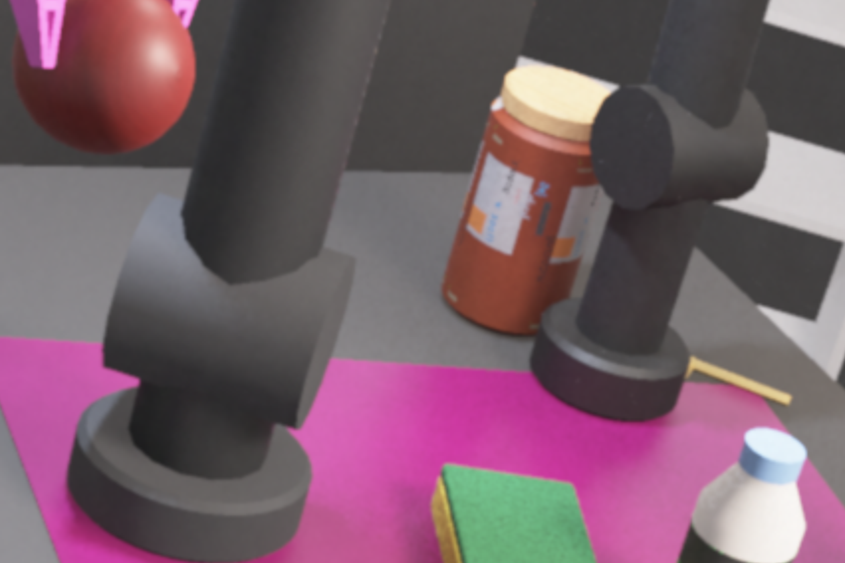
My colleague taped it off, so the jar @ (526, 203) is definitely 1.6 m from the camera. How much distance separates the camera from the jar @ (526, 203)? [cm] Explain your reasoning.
Distance ~ 160.0 cm (given)
There's nothing to calculate: the depth is 160.0 cm.
